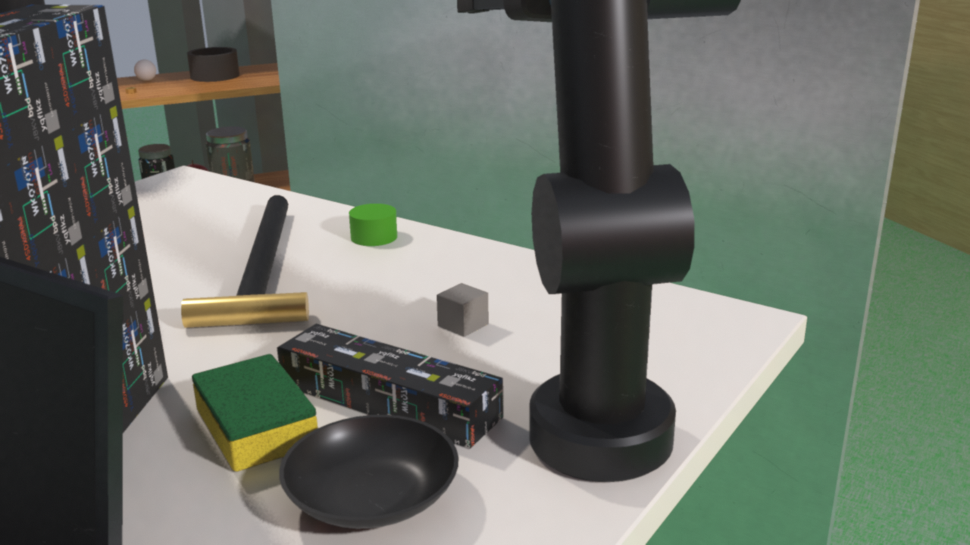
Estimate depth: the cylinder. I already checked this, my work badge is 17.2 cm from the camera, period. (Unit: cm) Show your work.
Actual size ≈ 5.1 cm
Edges: (349, 226), (396, 223)
Size in pixels = √((396 − 349)² + (226 − 223)²) = 47 px
Focal length ≈ 960 px
Depth = focal length × actual size ÷ size in pixels = 960 × 5.1 ÷ 47 = 104.2 cm
